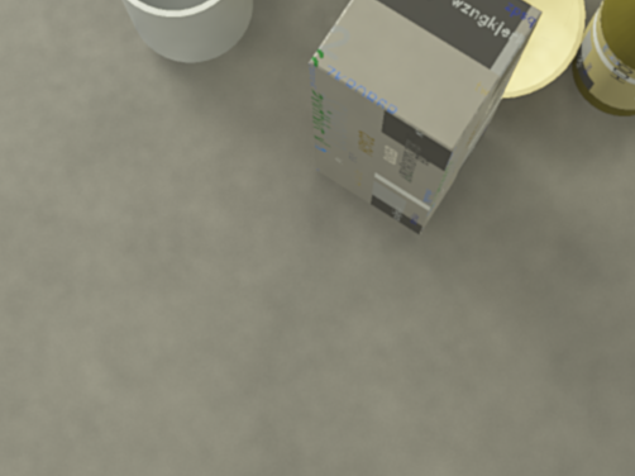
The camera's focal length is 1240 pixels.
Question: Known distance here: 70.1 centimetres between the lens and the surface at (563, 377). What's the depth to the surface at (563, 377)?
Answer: 70.1 centimetres

